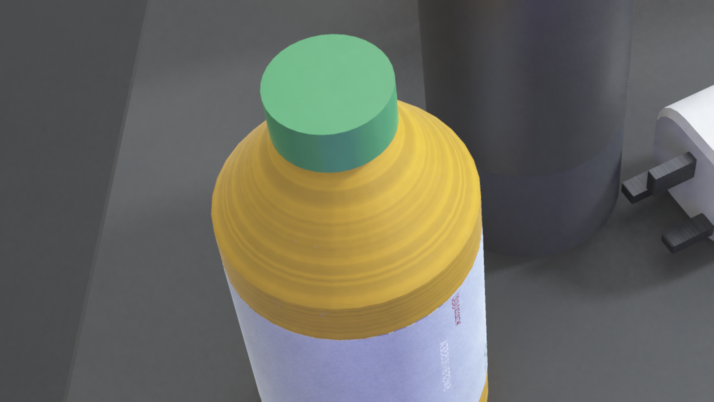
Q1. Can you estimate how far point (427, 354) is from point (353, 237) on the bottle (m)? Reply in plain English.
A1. 0.046m

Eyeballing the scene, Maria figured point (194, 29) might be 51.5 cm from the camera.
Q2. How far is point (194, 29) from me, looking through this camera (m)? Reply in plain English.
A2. Looks like 0.524m.

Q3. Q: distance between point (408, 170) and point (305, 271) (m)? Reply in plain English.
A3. I get 0.033m.

